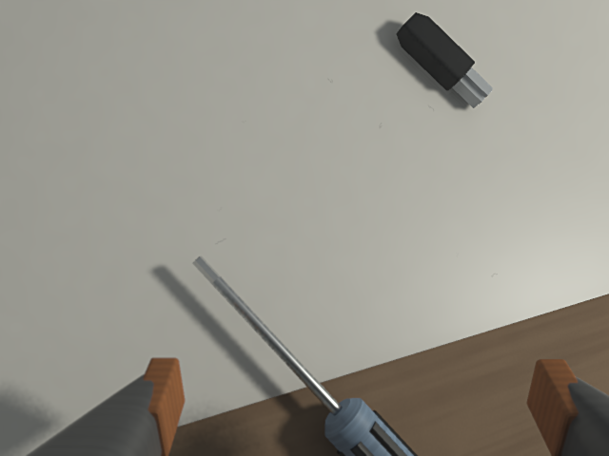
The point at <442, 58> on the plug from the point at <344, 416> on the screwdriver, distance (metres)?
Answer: 0.168 meters
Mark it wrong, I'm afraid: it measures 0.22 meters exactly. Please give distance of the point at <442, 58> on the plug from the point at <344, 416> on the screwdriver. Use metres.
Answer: 0.22 meters
